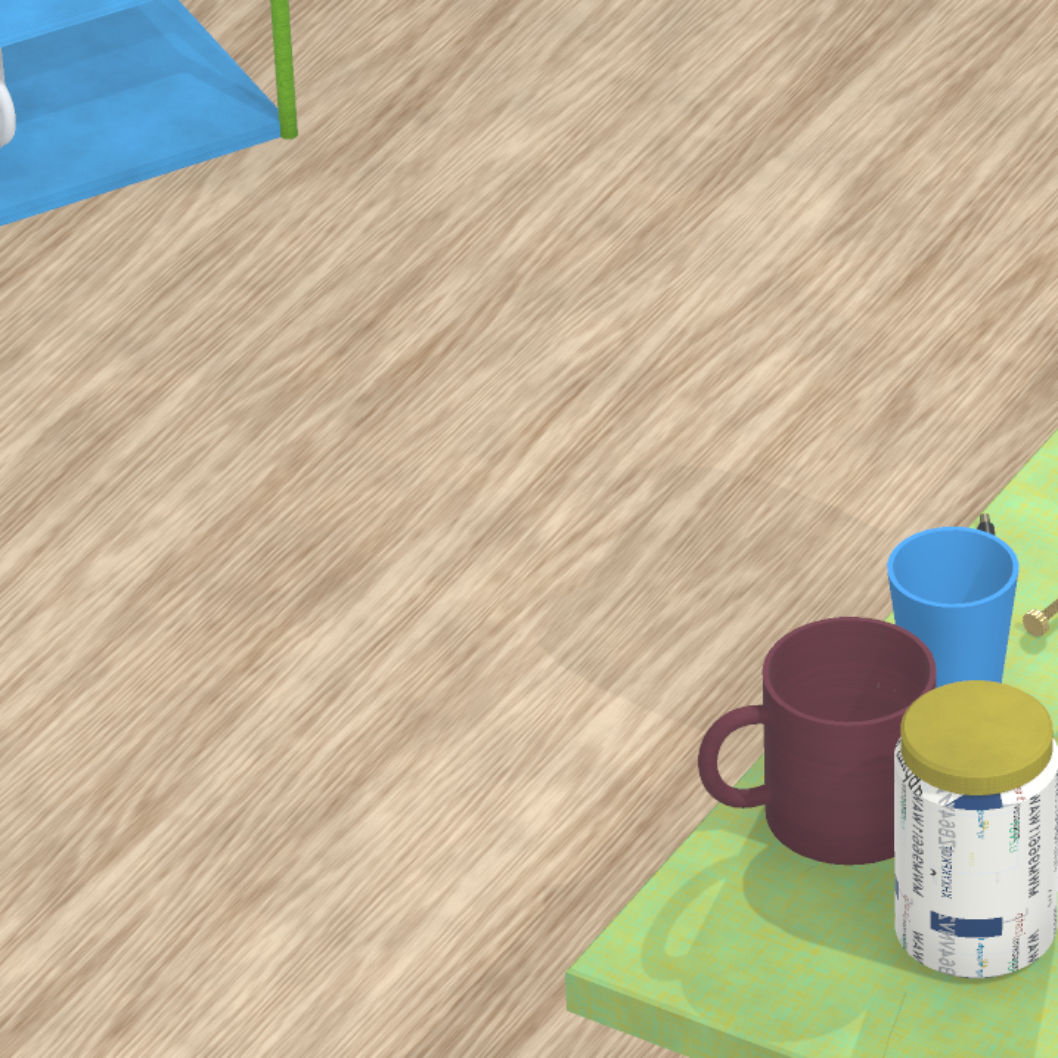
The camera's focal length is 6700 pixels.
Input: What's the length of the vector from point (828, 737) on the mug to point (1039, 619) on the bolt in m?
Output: 0.23 meters
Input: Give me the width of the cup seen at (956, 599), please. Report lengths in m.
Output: 0.06 meters
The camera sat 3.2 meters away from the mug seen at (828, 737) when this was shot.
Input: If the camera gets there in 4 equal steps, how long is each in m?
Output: 0.8 meters
